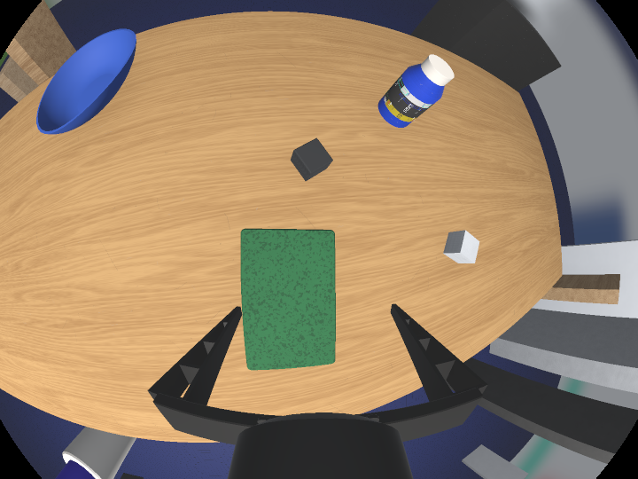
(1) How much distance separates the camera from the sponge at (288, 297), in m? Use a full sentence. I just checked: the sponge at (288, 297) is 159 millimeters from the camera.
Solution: In camera coordinates, the sponge at (288, 297) has a depth of 0.159 m.
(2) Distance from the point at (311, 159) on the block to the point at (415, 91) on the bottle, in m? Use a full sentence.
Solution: From the point at (415, 91) on the bottle to the point at (311, 159) on the block it is 0.12 m.
